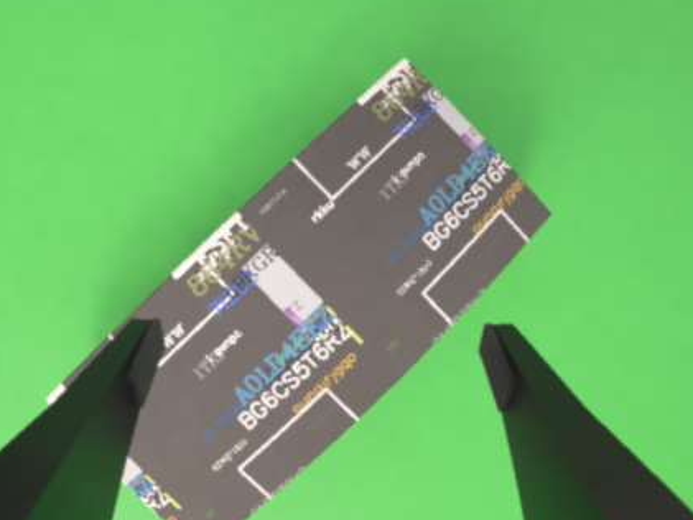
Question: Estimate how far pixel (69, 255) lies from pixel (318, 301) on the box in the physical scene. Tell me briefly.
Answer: The 3D distance between pixel (318, 301) on the box and pixel (69, 255) comes to 11.2 centimeters.

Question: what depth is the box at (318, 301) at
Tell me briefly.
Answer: The box at (318, 301) has a depth from the camera of 17.3 centimeters.

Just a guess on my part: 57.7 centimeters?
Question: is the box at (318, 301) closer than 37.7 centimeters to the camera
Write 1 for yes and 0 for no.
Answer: 1

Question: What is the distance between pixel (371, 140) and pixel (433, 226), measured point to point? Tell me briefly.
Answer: Taking depth into account, pixel (371, 140) and pixel (433, 226) are 3.5 centimeters apart.

